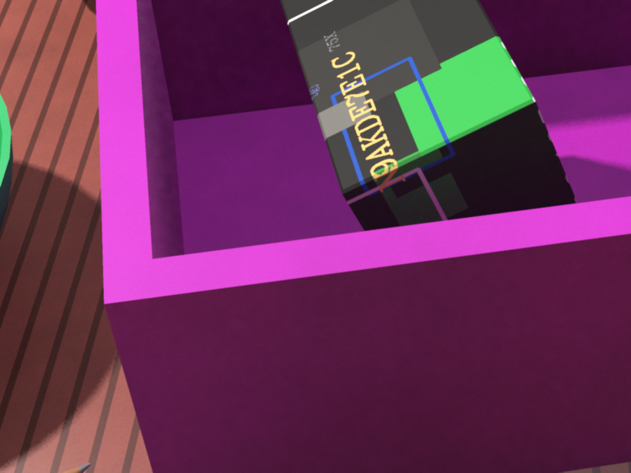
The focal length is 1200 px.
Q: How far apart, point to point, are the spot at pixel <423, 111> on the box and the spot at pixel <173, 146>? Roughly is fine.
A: Roughly 0.16 m in a straight line.
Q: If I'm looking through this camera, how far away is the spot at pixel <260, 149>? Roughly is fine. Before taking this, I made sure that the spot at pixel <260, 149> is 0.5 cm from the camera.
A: That 0.5 cm doesn't fit this picture. I'd estimate 0.5 m.
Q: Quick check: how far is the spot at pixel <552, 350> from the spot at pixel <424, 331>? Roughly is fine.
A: Looks like 0.04 m.
